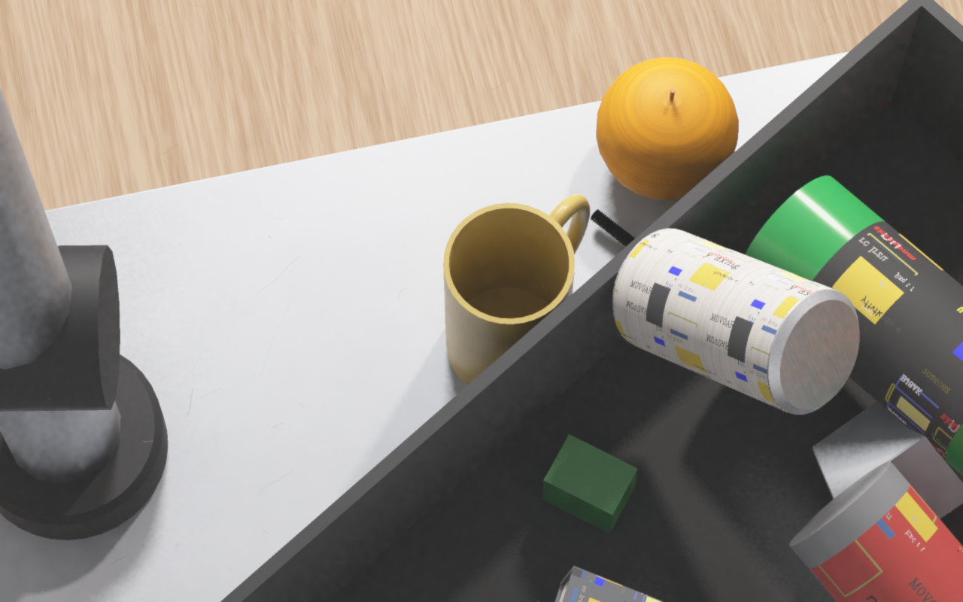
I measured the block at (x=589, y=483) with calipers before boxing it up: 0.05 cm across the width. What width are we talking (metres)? About 0.05 meters, going by the photo. Is 0.05 cm a typo?
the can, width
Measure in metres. 0.06 meters
